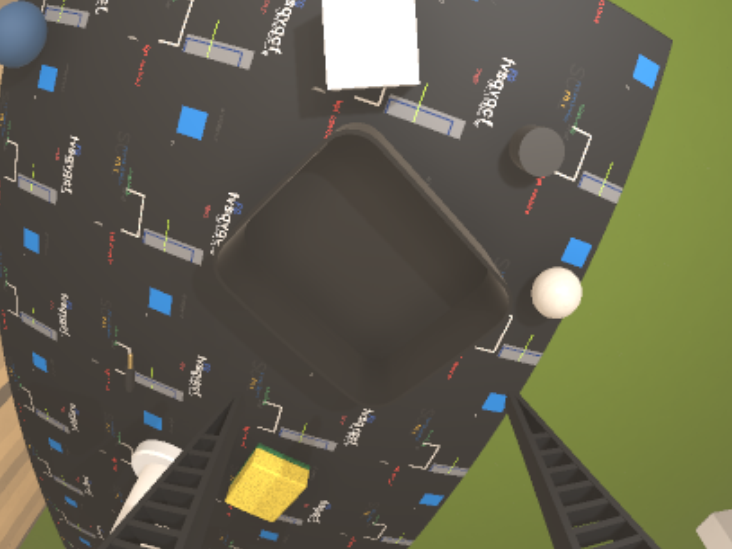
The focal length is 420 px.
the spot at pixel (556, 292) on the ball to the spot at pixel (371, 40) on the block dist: 21.4 centimetres
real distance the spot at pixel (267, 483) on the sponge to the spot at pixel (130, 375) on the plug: 17 centimetres
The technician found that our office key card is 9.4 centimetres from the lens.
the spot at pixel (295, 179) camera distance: 29.4 centimetres
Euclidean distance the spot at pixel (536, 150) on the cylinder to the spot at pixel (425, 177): 8.1 centimetres
